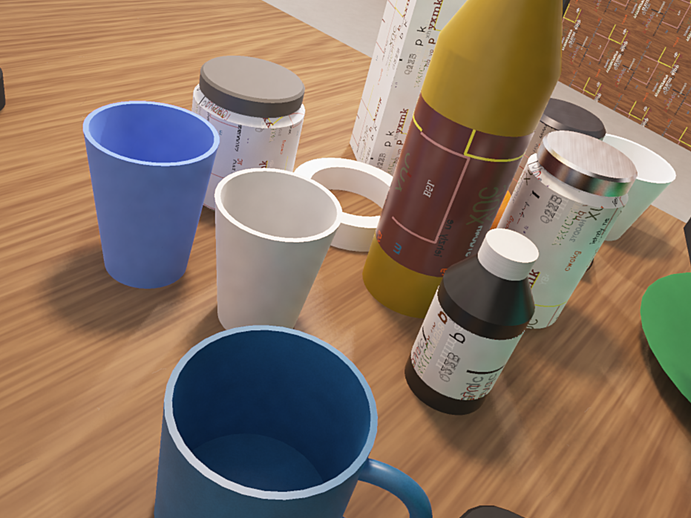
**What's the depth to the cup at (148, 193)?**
The camera is separated from the cup at (148, 193) by 14.1 in.

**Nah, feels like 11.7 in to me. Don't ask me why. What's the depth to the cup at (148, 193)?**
The depth of the cup at (148, 193) is 14.1 in.

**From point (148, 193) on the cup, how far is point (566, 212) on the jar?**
Taking depth into account, point (148, 193) on the cup and point (566, 212) on the jar are 10.3 in apart.

